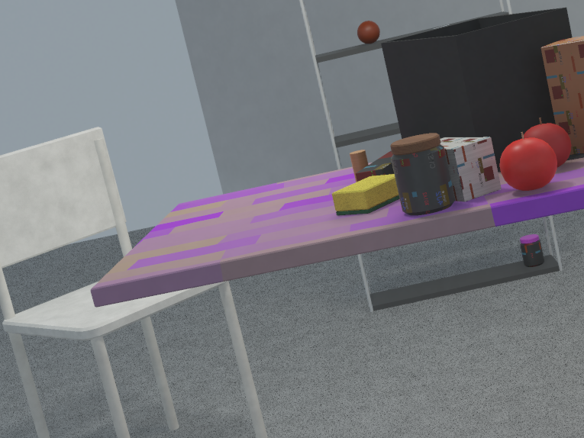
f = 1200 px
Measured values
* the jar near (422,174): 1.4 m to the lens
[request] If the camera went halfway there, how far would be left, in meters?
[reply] 0.7
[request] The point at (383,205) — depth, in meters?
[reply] 1.52
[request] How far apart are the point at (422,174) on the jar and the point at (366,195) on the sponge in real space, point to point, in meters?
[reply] 0.12
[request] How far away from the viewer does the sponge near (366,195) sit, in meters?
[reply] 1.5
